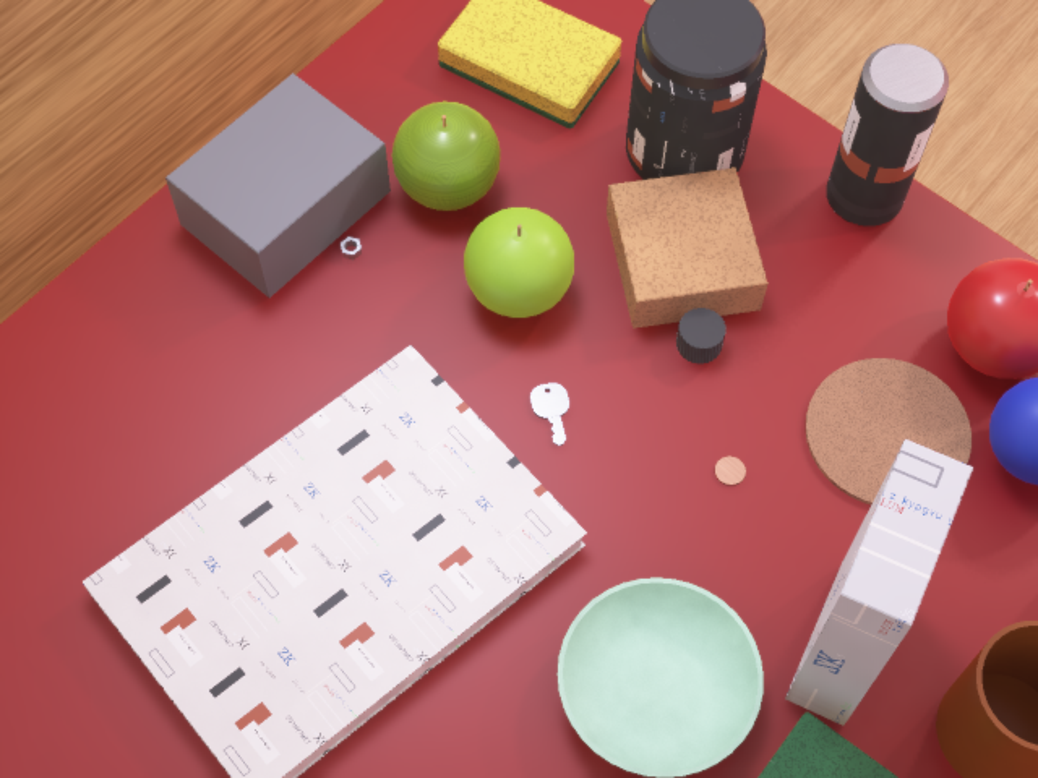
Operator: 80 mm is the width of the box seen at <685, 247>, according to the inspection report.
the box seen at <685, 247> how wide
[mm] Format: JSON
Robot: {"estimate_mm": 80}
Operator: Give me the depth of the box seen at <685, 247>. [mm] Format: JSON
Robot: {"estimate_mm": 925}
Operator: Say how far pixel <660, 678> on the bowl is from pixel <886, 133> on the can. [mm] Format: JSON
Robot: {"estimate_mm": 324}
